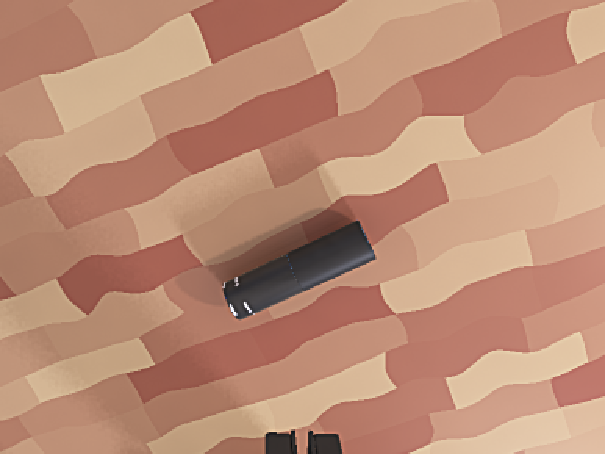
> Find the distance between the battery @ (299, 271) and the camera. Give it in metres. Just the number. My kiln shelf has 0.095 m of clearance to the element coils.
0.231
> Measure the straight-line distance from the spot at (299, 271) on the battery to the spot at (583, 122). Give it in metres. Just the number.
0.129
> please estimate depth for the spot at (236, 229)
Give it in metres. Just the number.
0.243
